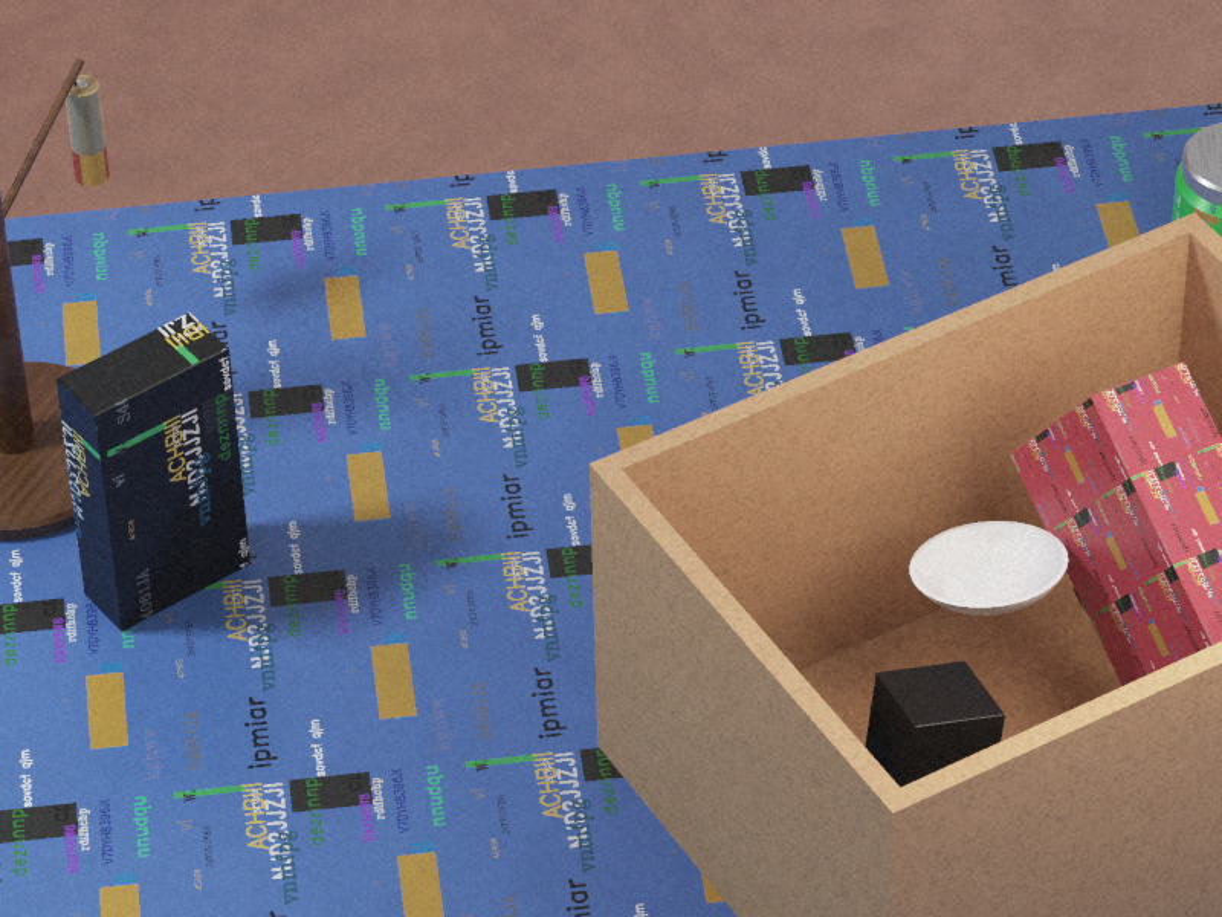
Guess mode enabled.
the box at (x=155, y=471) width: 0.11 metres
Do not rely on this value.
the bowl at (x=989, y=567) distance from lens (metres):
2.61
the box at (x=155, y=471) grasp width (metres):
0.1
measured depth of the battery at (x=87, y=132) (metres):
2.81
